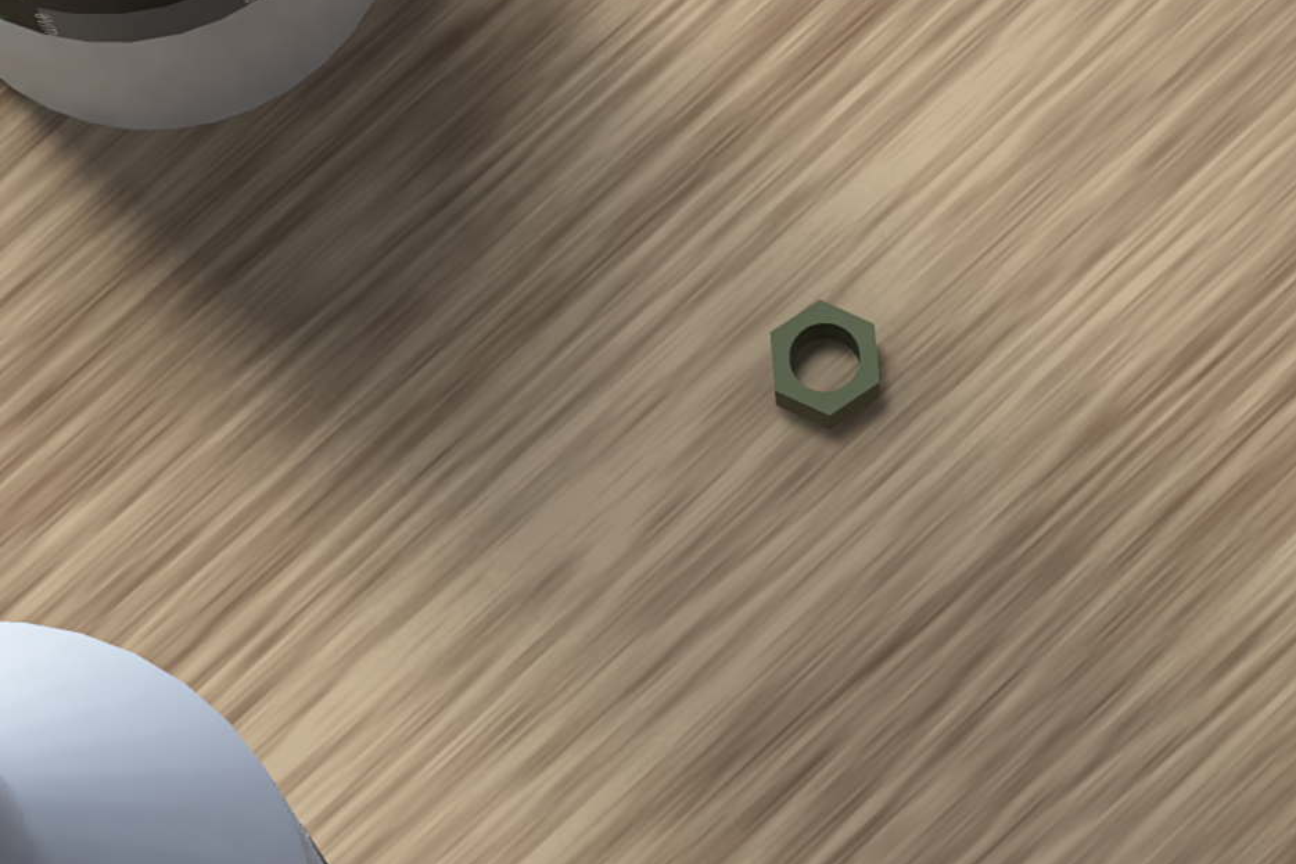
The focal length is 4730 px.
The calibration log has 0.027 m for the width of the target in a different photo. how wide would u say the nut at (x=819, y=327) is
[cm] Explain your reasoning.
Distance from the camera ≈ 72.2 cm
Opposite edges: (774, 368), (876, 360)
Size in pixels = √((876 - 774)² + (368 - 360)²) = 102 px
Real size = distance from the camera · size in pixels / focal length = 72.2 · 102 / 4730 = 1.6 cm
